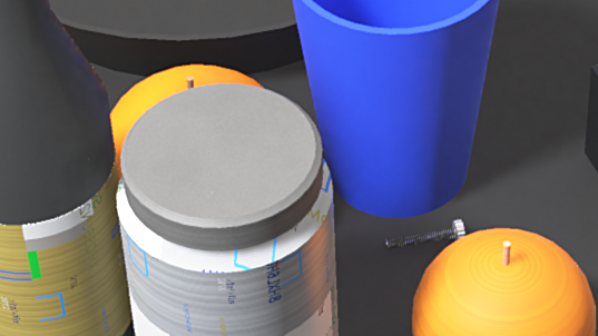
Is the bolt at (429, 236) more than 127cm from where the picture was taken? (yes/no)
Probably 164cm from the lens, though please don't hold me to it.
No.

